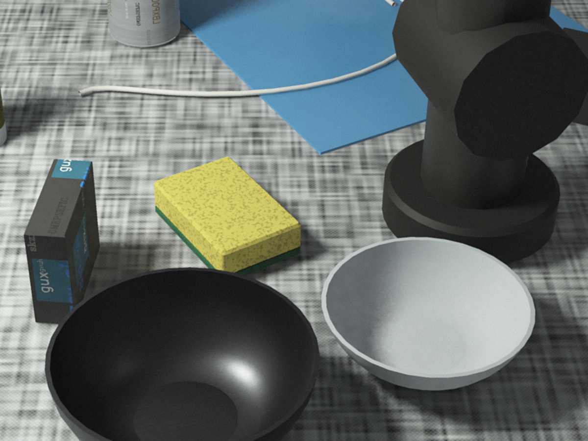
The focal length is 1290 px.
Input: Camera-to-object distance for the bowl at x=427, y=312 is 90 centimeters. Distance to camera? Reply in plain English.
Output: That's given as 90 centimeters.
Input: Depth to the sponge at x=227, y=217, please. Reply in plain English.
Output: That's 94.2 centimeters.
